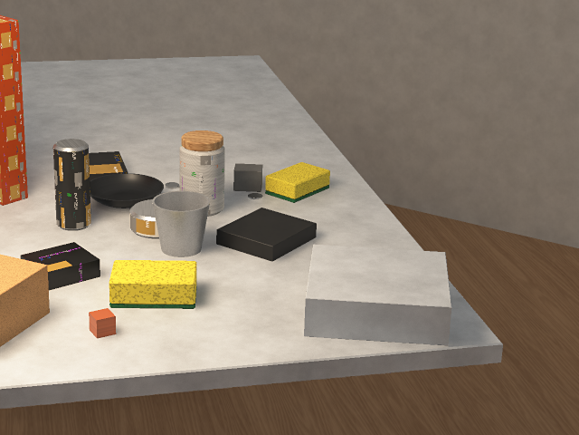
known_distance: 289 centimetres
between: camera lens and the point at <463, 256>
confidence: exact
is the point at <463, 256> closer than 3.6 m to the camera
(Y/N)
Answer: Y.
